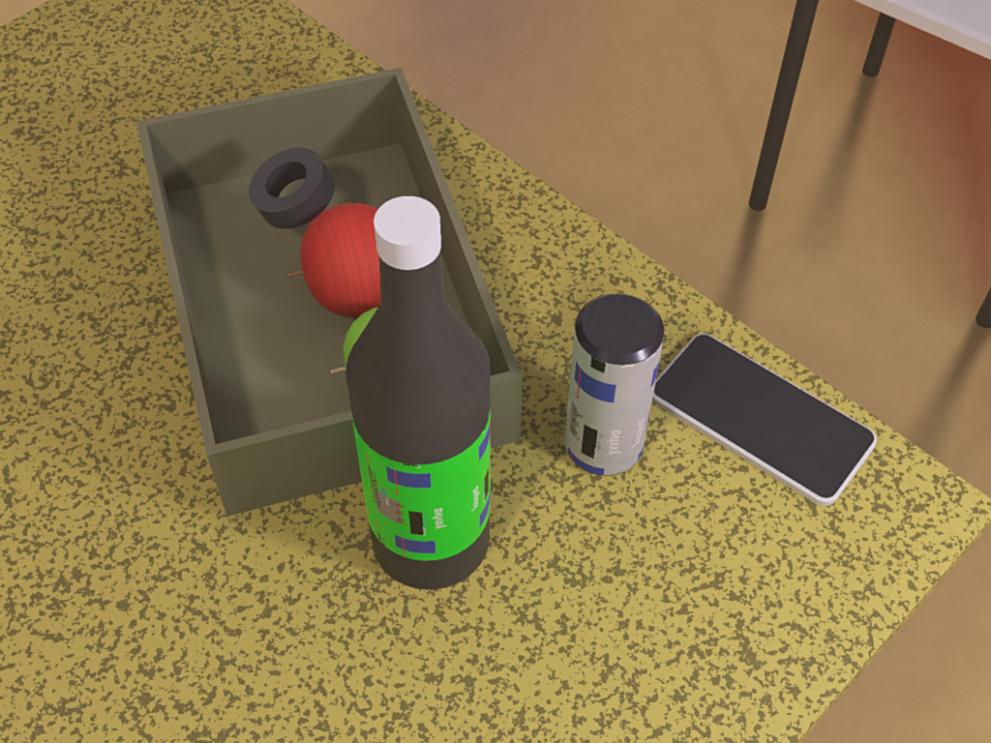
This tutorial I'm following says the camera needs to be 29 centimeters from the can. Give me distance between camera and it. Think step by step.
Real size ≈ 5.1 cm
Edge pixels: (570, 379), (653, 389)
Size in pixels = √((653 − 570)² + (389 − 379)²) = 84 px
Focal length ≈ 1300 px
Depth = focal length × real size / size in pixels = 1300 × 5.1 / 84 = 78.9 cm
